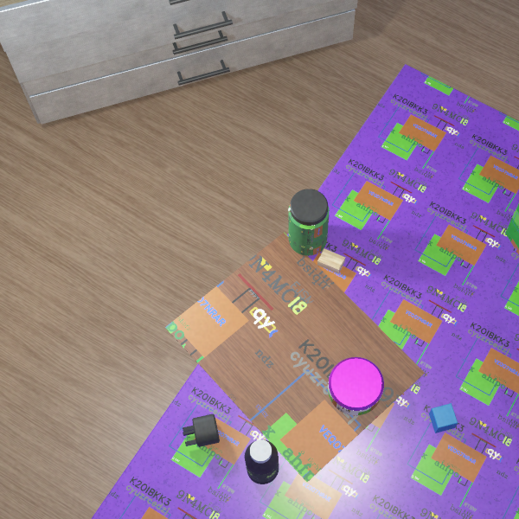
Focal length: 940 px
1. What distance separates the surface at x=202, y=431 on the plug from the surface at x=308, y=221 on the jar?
0.35 metres.
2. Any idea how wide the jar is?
0.06 metres.
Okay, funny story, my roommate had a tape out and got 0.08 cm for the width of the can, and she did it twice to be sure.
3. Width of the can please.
I think there's been a mix-up: it looks like 0.08 metres, not 0.08 cm.
